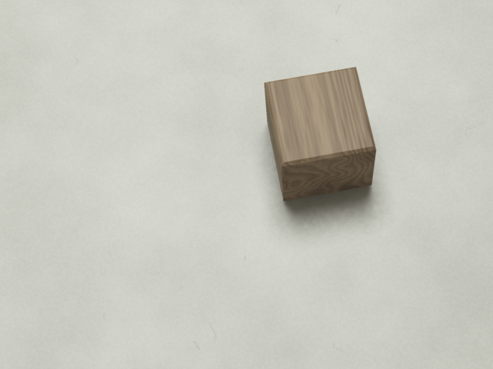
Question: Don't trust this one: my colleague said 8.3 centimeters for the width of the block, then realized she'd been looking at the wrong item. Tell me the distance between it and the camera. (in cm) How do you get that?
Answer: Physical span ≈ 3.1 cm
Edges: (271, 142), (369, 124)
Apparent span = √((369 − 271)² + (142 − 124)²) = 100 px
Focal length ≈ 1130 px
Distance from the camera = focal length × physical span ÷ apparent span = 1130 × 3.1 ÷ 100 = 35.0 cm
